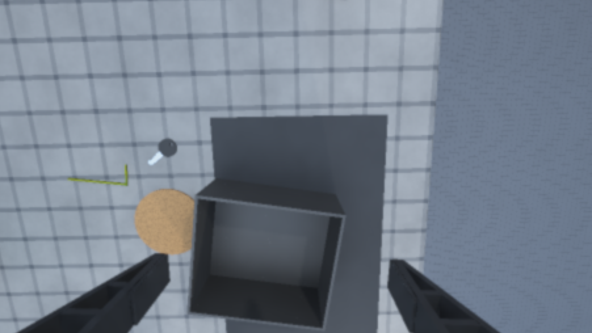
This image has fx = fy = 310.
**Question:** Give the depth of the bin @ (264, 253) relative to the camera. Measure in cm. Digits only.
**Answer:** 40.5

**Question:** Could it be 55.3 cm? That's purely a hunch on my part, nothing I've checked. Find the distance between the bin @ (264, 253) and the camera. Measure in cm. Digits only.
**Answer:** 40.5

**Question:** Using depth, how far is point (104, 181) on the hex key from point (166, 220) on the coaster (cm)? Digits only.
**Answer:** 8.9

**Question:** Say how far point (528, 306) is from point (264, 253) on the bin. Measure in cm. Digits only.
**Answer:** 146.9

